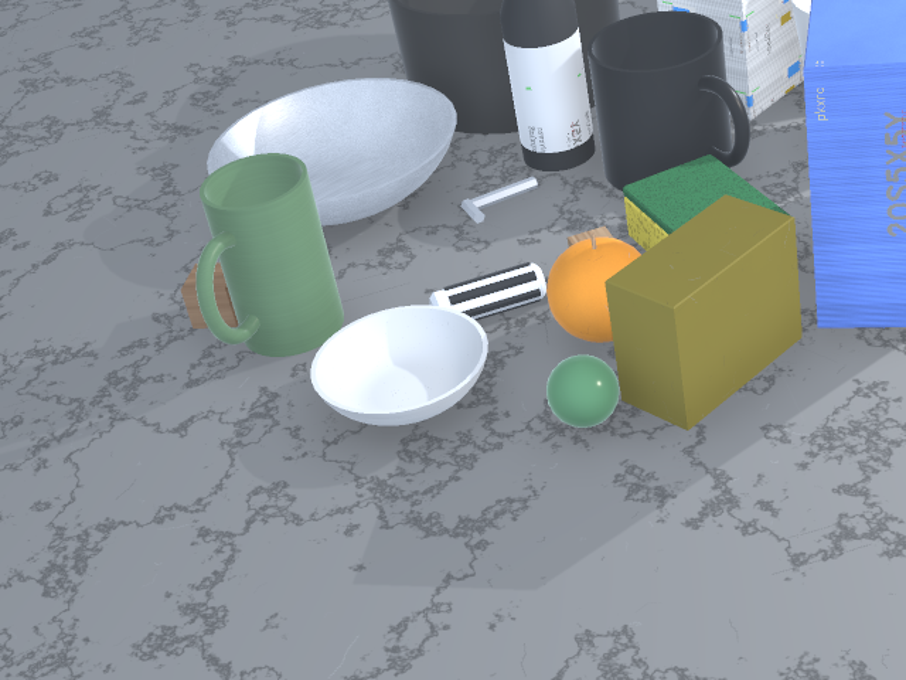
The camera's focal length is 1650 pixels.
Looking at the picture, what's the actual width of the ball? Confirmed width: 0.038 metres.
0.038 metres
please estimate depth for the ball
0.879 metres
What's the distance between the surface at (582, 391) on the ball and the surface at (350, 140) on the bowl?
0.397 metres
